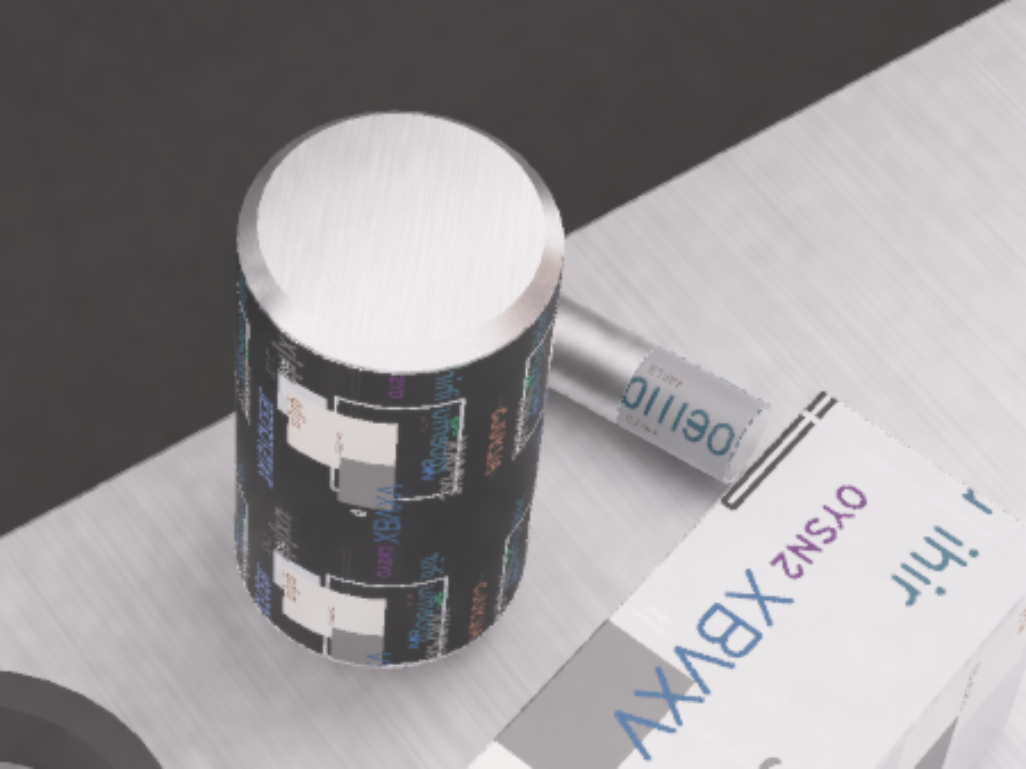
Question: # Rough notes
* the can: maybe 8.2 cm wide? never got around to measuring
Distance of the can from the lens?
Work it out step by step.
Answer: Real span ≈ 6.4 cm
Endpoints: (238, 388), (547, 392)
Span in the image = √((547 - 238)² + (392 - 388)²) = 309 px
Focal length ≈ 3630 px
Distance from the camera = focal length × real span / span in the image = 3630 × 6.4 / 309 = 75.2 cm
